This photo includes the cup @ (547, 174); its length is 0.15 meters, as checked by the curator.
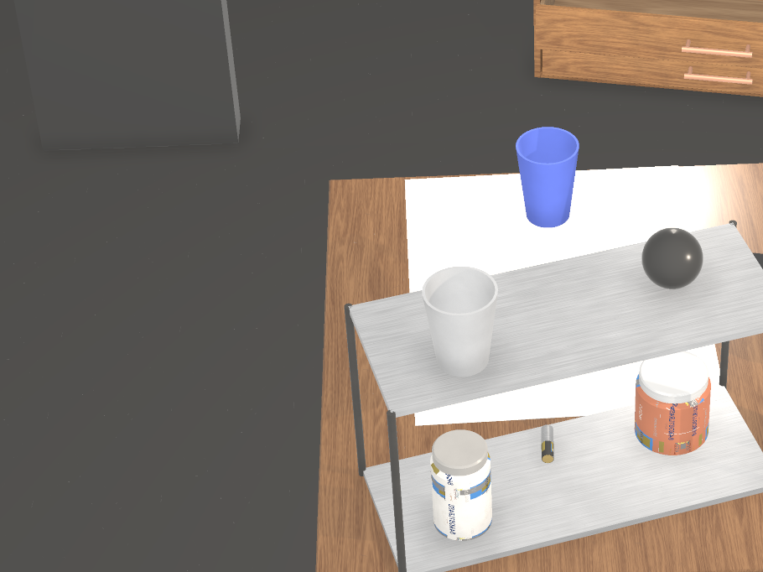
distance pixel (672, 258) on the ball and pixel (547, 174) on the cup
0.58 meters
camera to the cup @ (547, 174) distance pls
3.23 meters
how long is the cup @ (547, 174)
0.15 meters
